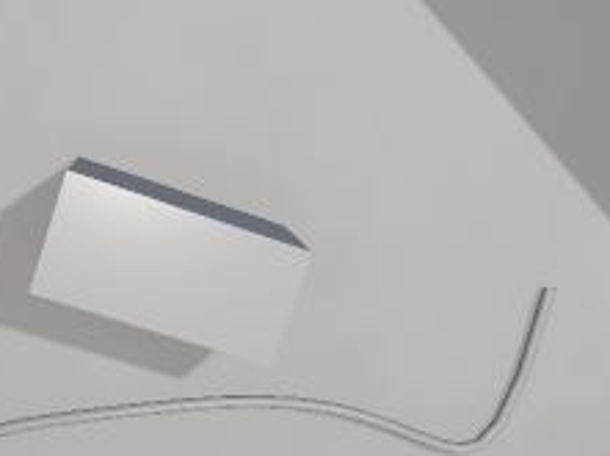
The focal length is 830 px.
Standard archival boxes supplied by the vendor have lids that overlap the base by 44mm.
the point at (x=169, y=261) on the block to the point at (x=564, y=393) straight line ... 200mm.
